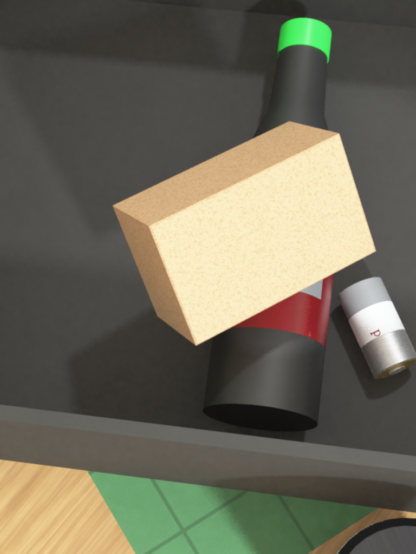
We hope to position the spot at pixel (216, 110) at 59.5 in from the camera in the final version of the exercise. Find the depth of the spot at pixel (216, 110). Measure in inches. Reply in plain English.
It's about 26.5 in away.

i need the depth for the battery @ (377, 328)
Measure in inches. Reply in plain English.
The camera is 23.5 in from the battery @ (377, 328).

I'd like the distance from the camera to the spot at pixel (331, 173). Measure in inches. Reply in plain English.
Its depth is about 20.6 in.

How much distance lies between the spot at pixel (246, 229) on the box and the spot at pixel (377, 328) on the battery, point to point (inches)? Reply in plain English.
approx 4.8 in

